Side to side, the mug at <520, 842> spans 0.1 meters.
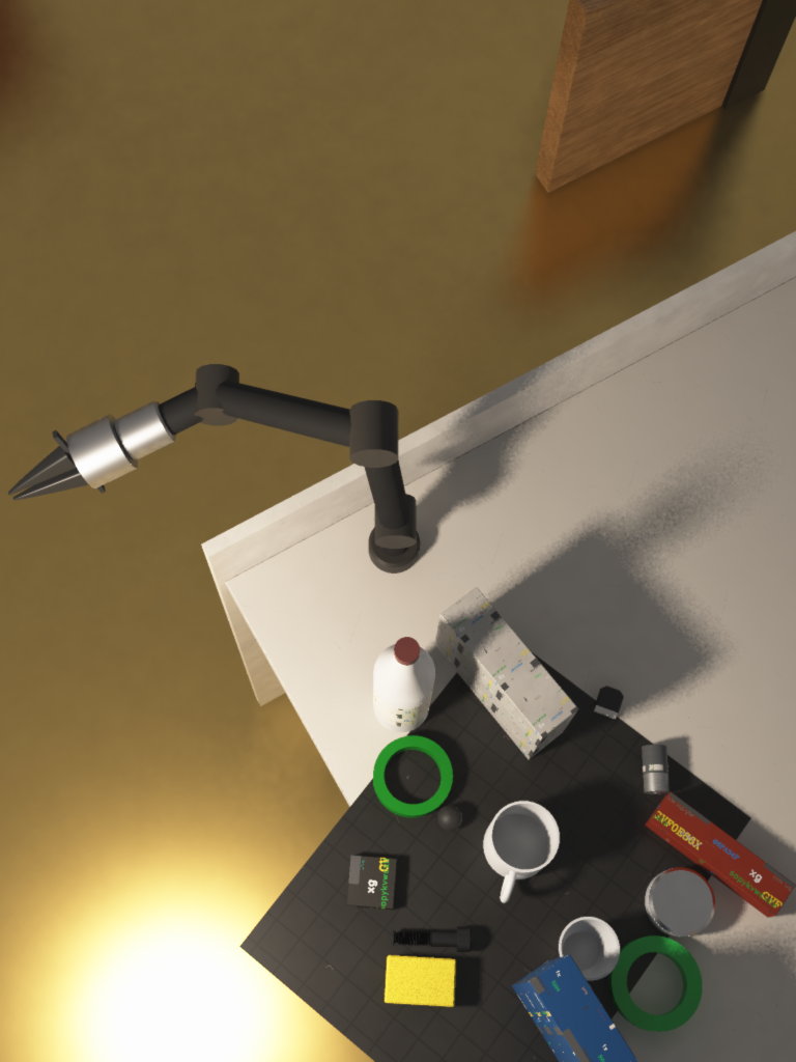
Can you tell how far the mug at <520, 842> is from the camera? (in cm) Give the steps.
Real size ≈ 10.0 cm (as stated)
Endpoints: (492, 866), (548, 813)
Size in pixels = √((548 − 492)² + (866 − 813)²) = 77 px
Focal length ≈ 1400 px
Distance = focal length × real size ÷ size in pixels = 1400 × 10.0 ÷ 77 = 181.8 cm
